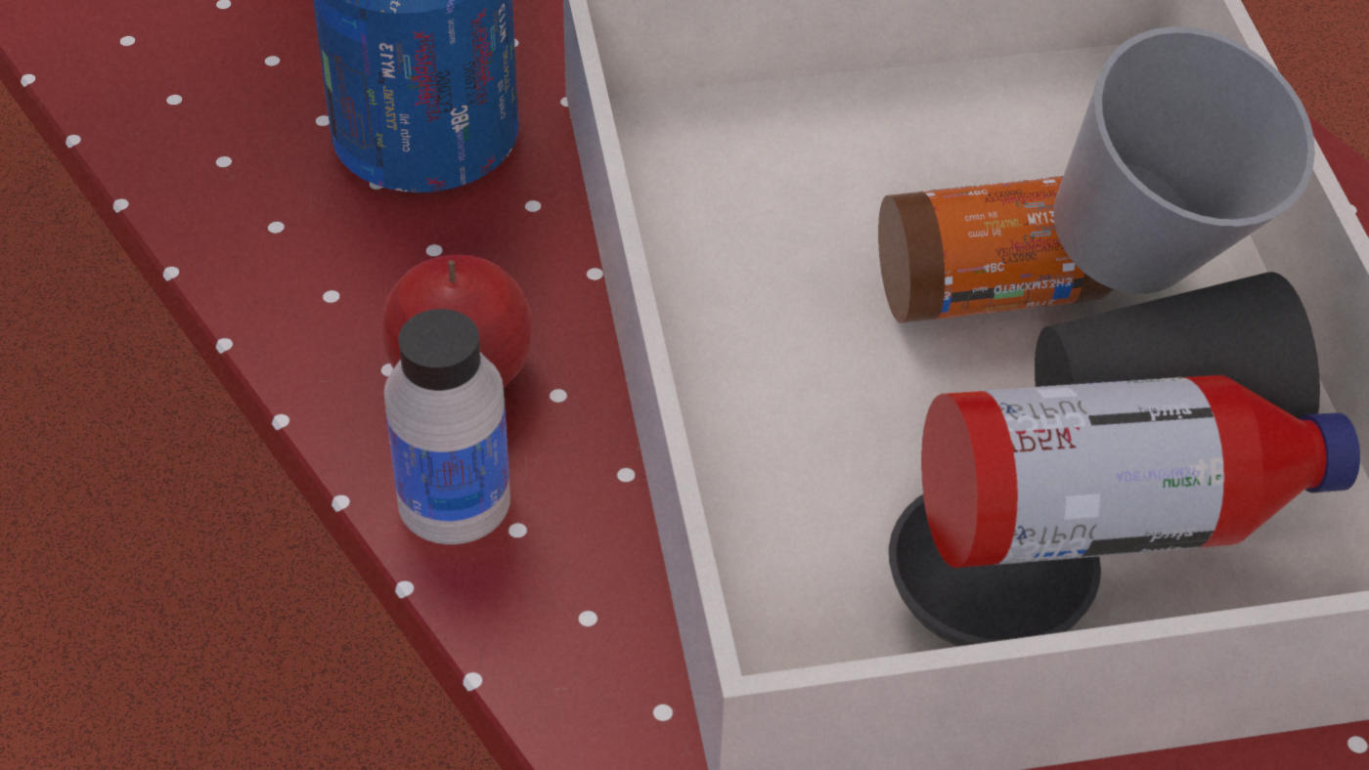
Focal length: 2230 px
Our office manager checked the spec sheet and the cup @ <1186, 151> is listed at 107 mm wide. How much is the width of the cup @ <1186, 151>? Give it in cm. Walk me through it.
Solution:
True span = 10.7 cm, as given
No estimate is needed, so the answer is 10.7 cm.
